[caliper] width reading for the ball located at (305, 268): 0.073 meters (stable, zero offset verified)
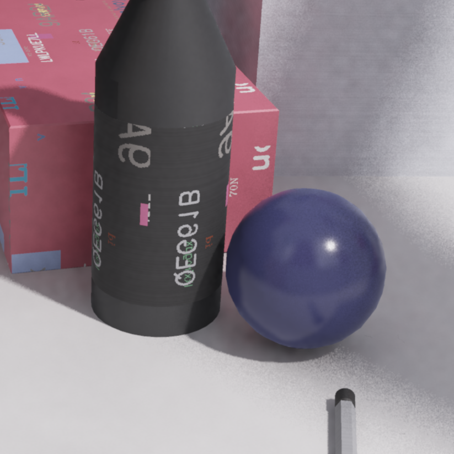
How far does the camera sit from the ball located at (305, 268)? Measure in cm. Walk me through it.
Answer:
Physical size: about 7.3 cm (your figure)
Endpoints: (225, 268), (386, 268)
Apparent size = 386 - 225 = 161 px
Focal length: about 1240 px
Depth = focal length * physical size / apparent size = 1240 * 7.3 / 161 = 56.2 cm
